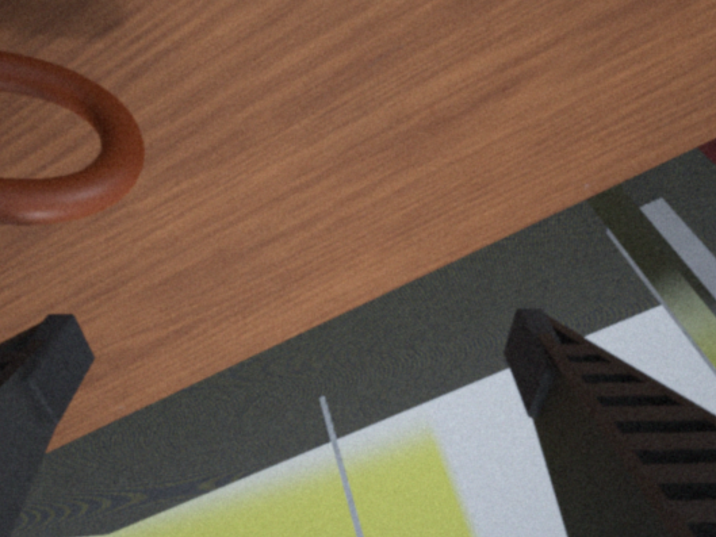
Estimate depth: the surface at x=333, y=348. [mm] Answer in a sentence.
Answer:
The distance between the lens and the surface at x=333, y=348 is 2679 mm.
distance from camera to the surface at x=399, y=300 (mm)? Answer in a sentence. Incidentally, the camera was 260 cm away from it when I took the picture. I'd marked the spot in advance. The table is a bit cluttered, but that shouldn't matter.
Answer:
The depth of the surface at x=399, y=300 is 2600 mm.
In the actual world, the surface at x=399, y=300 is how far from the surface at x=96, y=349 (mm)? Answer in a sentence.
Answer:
The Euclidean distance from the surface at x=399, y=300 to the surface at x=96, y=349 measures 2354 mm.
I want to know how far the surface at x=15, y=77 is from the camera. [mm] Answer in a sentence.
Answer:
Measured from the camera, the surface at x=15, y=77 is 119 mm away.
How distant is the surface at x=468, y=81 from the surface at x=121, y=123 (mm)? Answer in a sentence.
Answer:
Between the surface at x=121, y=123 and the surface at x=468, y=81, the distance is 143 mm.
